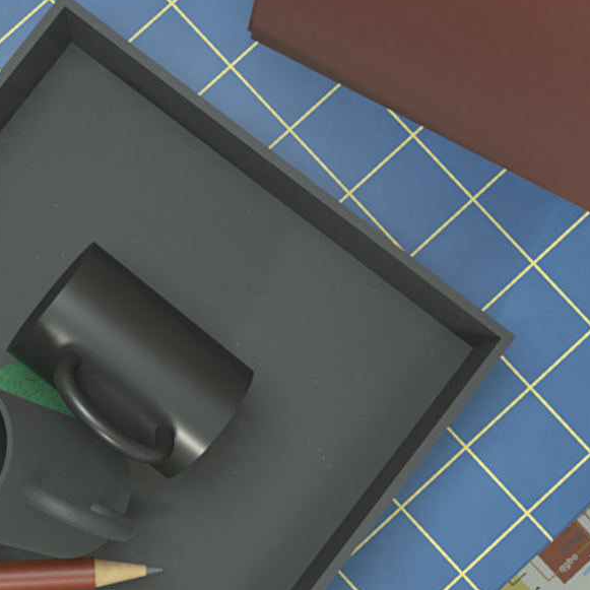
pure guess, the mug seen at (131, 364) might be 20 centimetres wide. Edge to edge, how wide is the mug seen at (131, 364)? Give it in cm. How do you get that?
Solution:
Depth ≈ 78.8 cm
Endpoints: (44, 297), (216, 437)
Span in pixels = √((216 − 44)² + (437 − 297)²) = 222 px
Focal length ≈ 1570 px
Physical span = depth × span in pixels / focal length = 78.8 × 222 / 1570 = 11.1 cm
